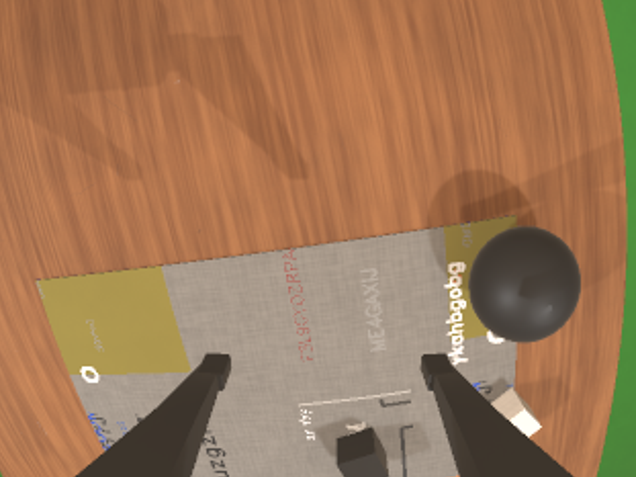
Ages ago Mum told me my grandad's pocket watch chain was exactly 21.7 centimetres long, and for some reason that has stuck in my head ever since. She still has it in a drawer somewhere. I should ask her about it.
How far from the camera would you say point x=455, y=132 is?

24.5 centimetres

